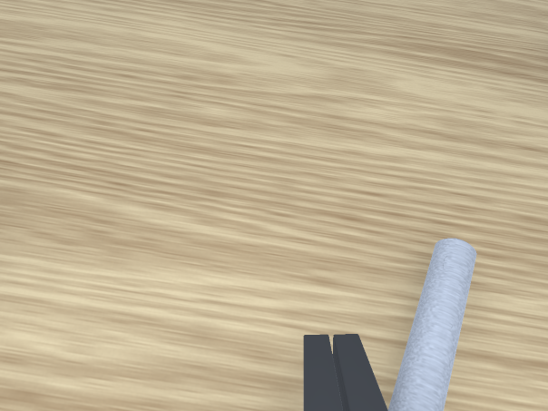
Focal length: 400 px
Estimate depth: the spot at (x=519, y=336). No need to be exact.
roughly 10 centimeters
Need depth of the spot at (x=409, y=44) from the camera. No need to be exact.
roughly 17 centimeters
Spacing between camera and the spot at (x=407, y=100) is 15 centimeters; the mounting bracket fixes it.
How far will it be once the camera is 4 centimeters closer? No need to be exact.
11 centimeters
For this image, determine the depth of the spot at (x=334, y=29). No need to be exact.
roughly 17 centimeters
